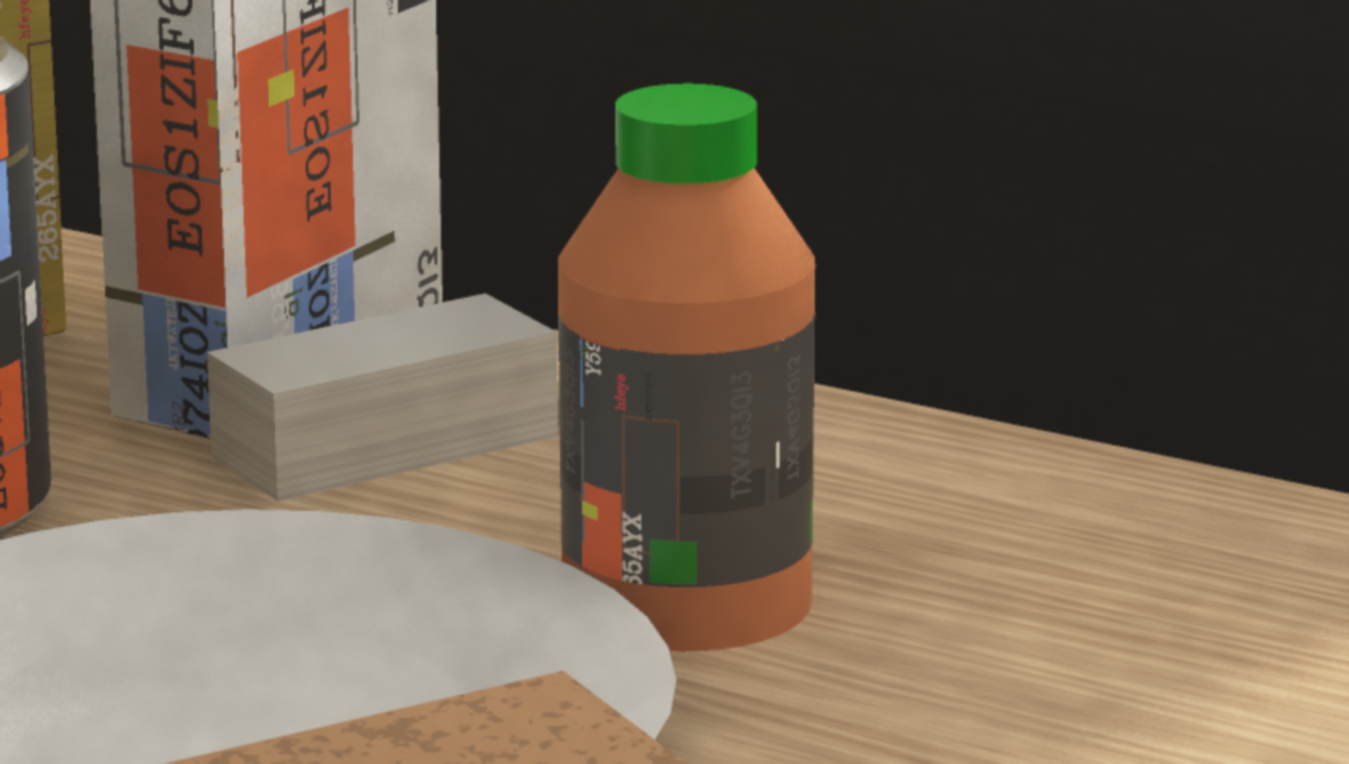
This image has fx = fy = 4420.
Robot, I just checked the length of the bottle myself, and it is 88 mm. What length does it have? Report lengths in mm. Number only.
88
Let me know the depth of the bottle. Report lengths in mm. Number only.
674
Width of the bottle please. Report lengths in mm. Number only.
40
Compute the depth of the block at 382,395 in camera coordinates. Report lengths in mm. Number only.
754
